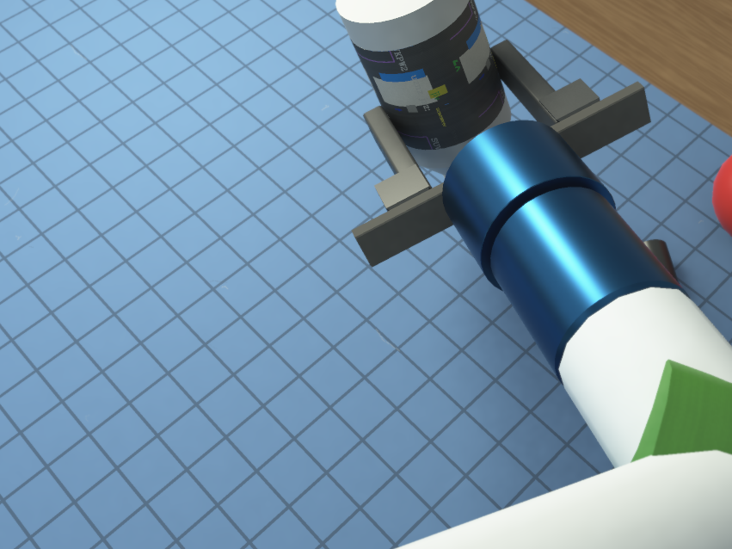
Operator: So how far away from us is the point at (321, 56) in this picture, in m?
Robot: around 0.588 m
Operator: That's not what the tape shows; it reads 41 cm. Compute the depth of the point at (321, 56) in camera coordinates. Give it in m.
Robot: 0.41 m
